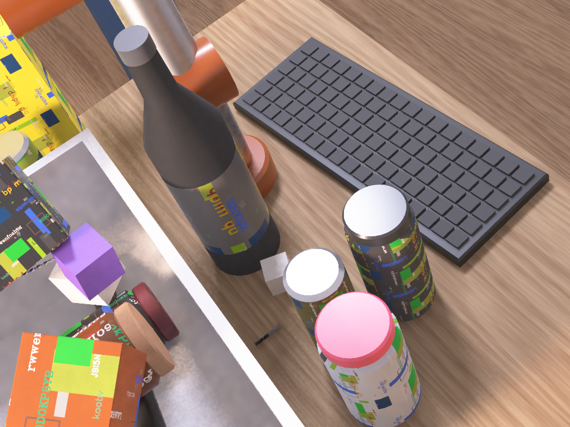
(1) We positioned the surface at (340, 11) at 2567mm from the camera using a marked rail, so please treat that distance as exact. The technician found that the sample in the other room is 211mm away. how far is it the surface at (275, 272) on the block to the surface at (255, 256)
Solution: 36mm
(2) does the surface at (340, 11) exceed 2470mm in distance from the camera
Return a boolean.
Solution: true
